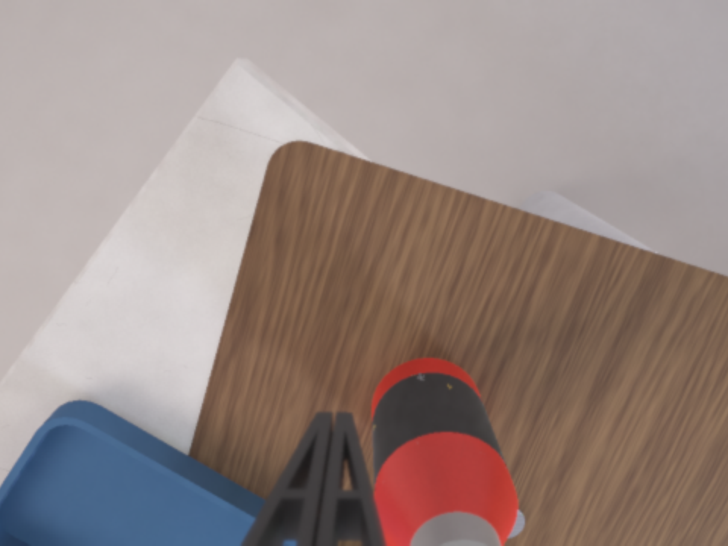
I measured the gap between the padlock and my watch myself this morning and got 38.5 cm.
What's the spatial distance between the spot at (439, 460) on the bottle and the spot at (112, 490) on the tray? 17.5 cm
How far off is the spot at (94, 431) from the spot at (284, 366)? 8.7 cm
